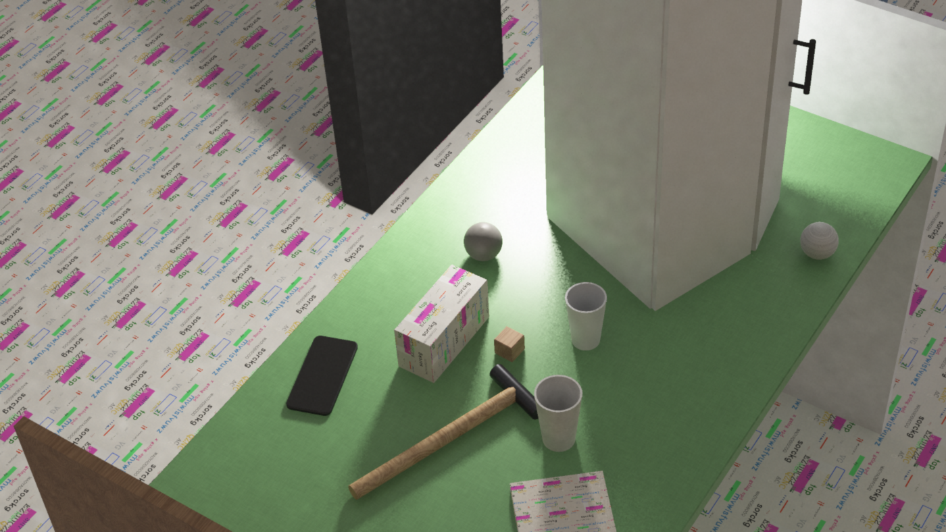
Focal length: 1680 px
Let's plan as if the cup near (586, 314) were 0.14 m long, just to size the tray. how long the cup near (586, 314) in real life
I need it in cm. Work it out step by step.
Distance from the camera: about 269.8 cm
Endpoints: (585, 282), (585, 350)
Size in pixels = 350 - 282 = 68 px
True size = distance from the camera * size in pixels / focal length = 269.8 * 68 / 1680 = 10.9 cm
